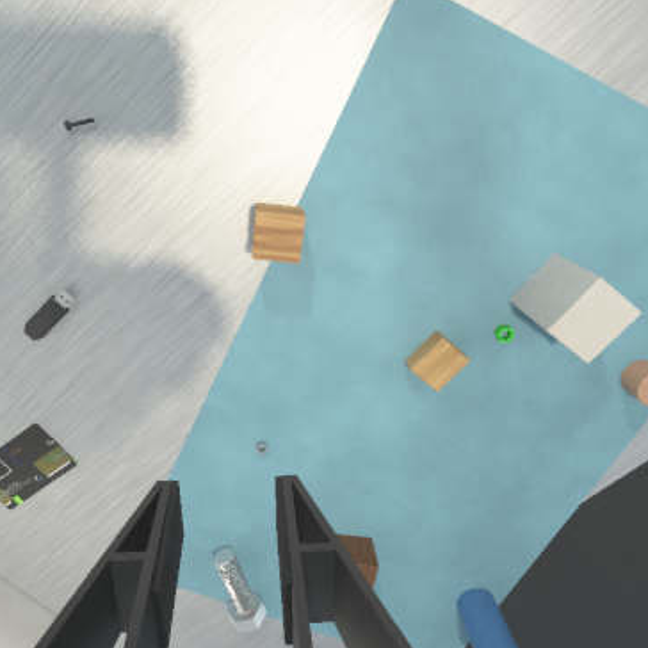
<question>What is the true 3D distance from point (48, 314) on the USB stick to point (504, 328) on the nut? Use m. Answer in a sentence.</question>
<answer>The Euclidean distance from point (48, 314) on the USB stick to point (504, 328) on the nut measures 0.362 m.</answer>
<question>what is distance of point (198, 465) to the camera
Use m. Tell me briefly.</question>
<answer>The depth of point (198, 465) is 0.491 m.</answer>
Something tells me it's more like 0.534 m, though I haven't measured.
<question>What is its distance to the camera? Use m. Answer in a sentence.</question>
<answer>Relative to the camera, point (198, 465) sits at a depth of 0.491 m.</answer>
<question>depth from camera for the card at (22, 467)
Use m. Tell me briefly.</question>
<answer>The card at (22, 467) is at a depth of 0.473 m.</answer>
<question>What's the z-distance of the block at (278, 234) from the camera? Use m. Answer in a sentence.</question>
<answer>The camera is separated from the block at (278, 234) by 0.385 m.</answer>
